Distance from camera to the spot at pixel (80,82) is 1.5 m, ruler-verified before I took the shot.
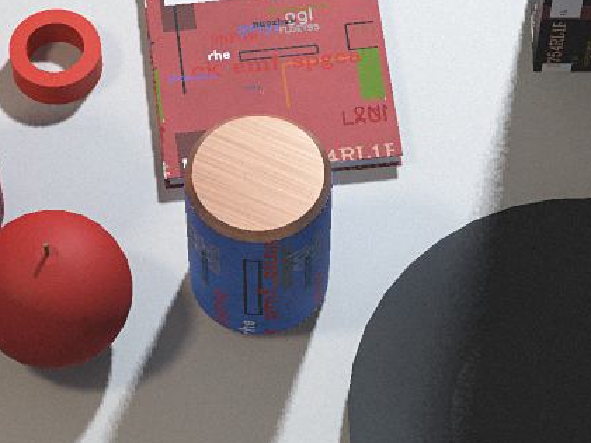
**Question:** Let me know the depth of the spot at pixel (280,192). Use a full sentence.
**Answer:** The range from the camera to the spot at pixel (280,192) is 1.36 m.

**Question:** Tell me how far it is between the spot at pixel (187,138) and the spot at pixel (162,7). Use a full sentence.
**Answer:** A straight line from the spot at pixel (187,138) to the spot at pixel (162,7) would be 0.08 m long.

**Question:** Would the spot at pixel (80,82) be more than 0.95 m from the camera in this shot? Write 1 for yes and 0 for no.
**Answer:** 1

